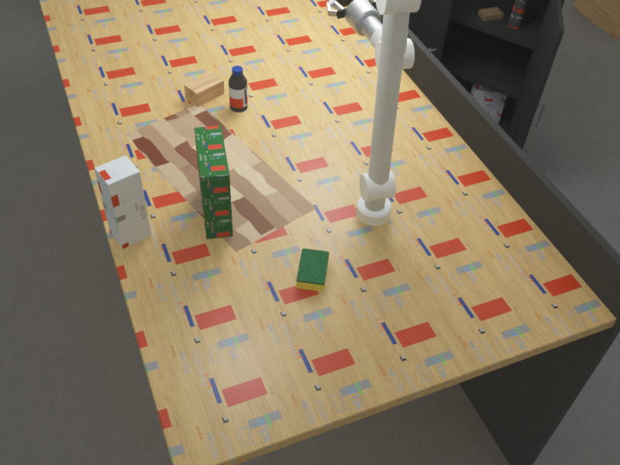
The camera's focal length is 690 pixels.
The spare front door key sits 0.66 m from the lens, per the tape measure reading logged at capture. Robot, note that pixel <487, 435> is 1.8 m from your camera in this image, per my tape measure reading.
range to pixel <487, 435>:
1.8 m
